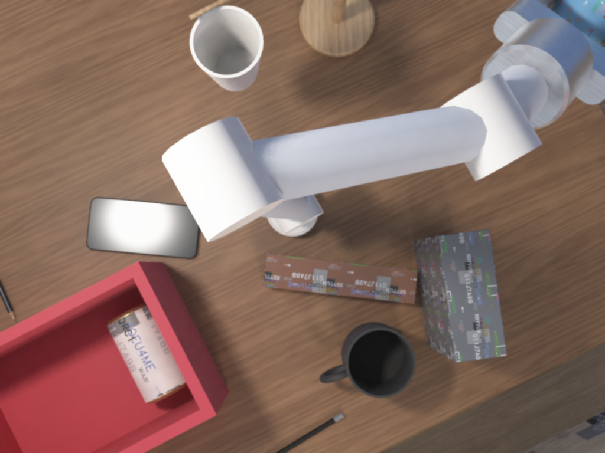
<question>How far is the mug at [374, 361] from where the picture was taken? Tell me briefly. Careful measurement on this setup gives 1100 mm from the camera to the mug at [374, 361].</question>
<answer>The mug at [374, 361] sits 1100 mm from the camera.</answer>
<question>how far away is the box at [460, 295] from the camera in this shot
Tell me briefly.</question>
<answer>Measured from the camera, the box at [460, 295] is 906 mm away.</answer>
